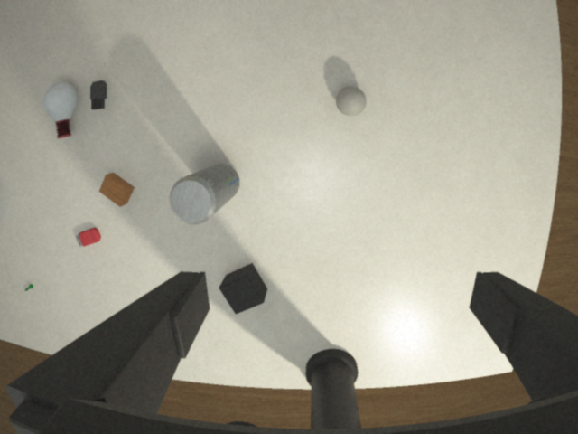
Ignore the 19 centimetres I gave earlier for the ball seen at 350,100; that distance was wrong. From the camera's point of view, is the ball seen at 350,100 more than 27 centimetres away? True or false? true
